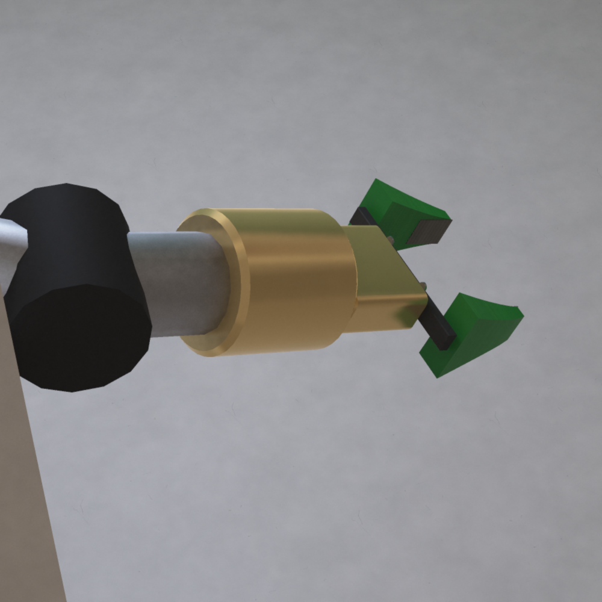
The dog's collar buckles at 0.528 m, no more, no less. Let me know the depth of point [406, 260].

2.005 m

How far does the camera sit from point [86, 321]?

0.641 m

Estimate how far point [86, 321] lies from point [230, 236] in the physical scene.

0.087 m

